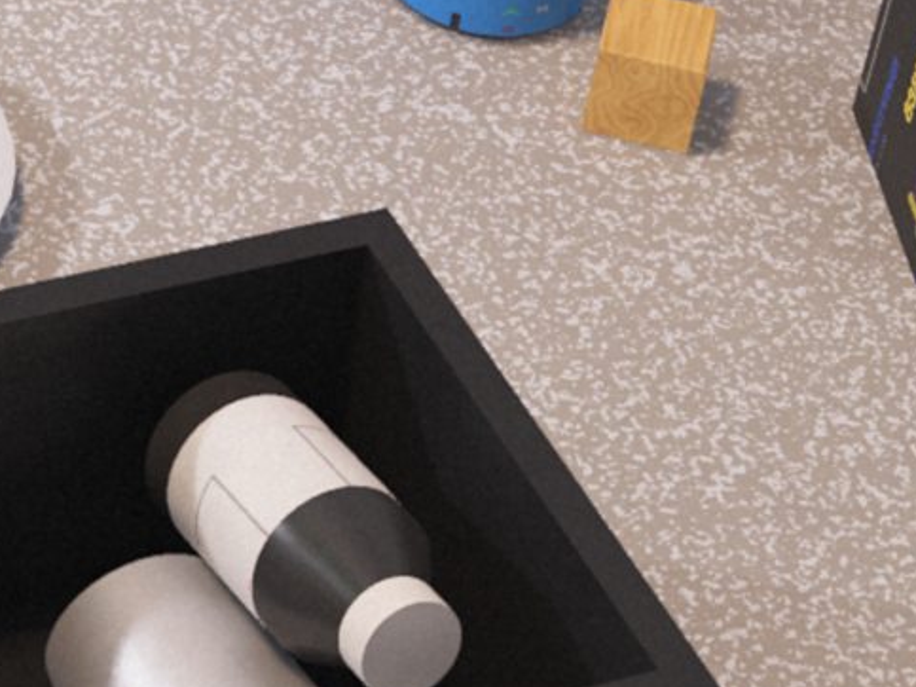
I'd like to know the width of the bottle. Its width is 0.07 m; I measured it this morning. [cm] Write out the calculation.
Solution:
True size = 7.0 cm (as stated)
Answer: 7.0 cm
